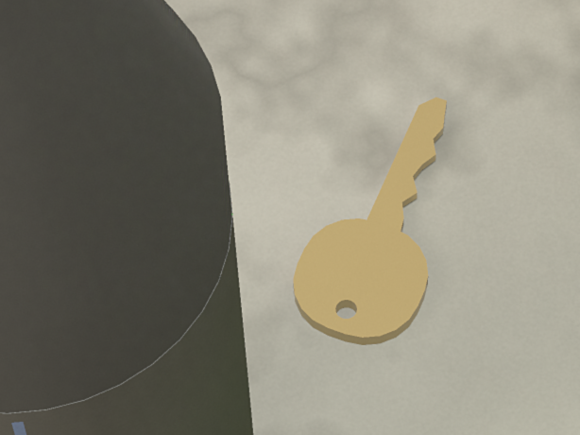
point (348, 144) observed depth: 50.2 cm
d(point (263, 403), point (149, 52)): 16.3 cm
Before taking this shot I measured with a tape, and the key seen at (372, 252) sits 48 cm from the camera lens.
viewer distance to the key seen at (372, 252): 48 cm
